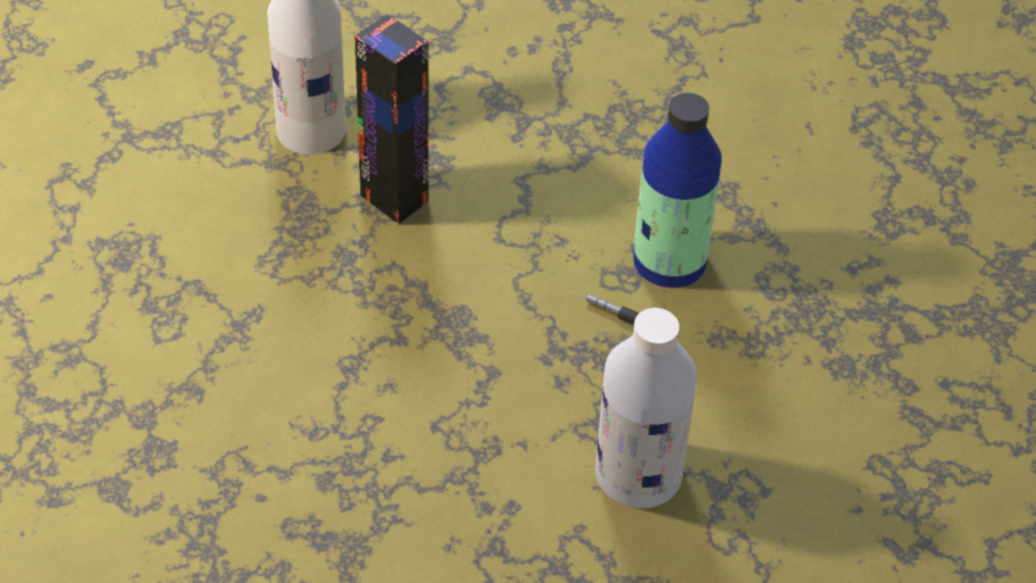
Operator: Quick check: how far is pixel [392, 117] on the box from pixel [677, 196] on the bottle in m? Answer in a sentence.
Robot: It's about 0.23 metres.
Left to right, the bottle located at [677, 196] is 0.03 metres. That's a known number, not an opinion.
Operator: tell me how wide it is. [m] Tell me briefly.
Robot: 0.03 metres wide.
